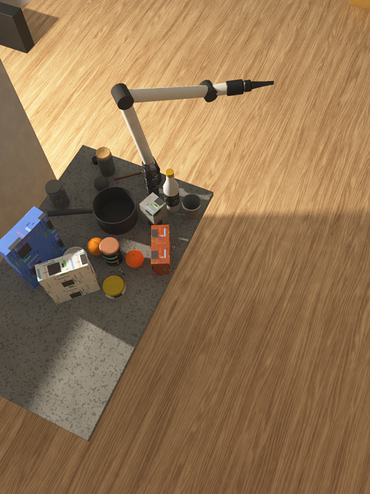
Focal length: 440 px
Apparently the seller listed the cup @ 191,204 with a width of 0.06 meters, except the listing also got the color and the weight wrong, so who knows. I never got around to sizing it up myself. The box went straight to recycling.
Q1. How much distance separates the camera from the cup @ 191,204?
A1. around 1.79 meters

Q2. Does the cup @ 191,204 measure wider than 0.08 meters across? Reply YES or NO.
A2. NO

